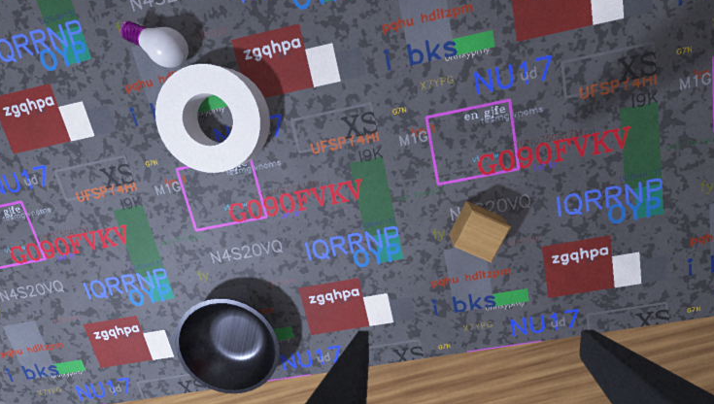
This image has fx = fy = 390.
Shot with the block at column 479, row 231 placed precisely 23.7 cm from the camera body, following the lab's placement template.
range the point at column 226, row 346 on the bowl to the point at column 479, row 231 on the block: 20.5 cm
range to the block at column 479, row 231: 23.7 cm
